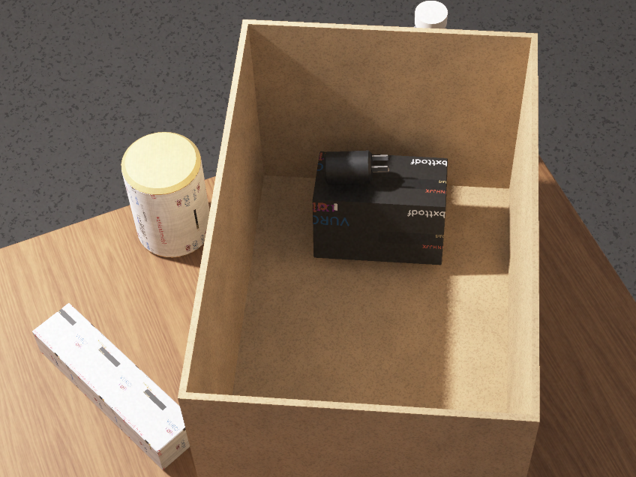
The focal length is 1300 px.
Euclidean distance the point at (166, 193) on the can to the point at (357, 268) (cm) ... 20.2
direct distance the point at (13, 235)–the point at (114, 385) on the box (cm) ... 106.6
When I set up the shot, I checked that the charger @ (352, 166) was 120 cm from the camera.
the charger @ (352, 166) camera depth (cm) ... 120
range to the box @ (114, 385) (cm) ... 116.3
